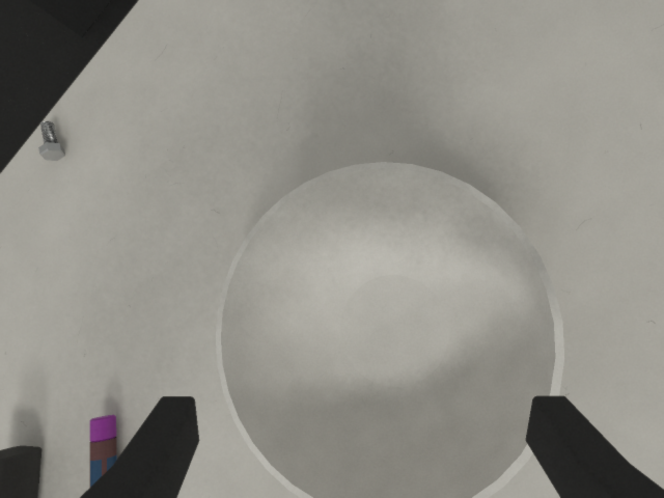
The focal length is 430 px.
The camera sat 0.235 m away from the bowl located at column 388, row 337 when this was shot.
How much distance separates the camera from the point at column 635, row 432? roughly 0.194 m
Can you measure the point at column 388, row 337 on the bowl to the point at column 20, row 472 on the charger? roughly 0.271 m
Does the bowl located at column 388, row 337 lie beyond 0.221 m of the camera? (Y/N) Y
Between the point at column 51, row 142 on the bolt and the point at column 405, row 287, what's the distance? roughly 0.306 m
